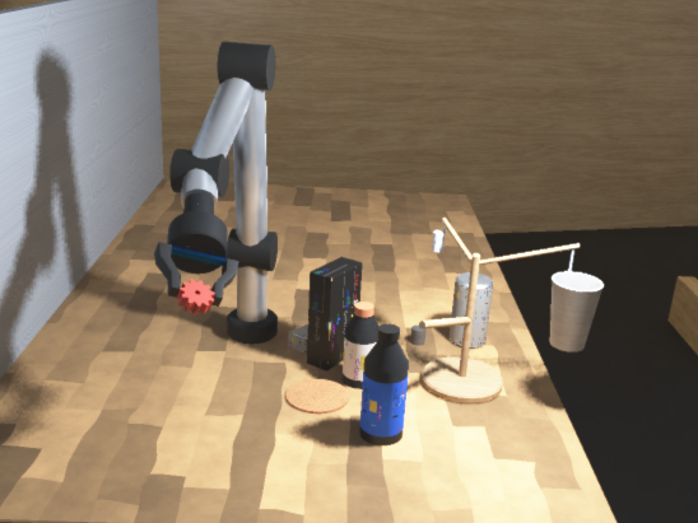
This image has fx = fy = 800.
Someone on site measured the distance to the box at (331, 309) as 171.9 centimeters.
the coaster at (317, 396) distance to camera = 165.7 centimeters
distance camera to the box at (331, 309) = 171.9 centimeters
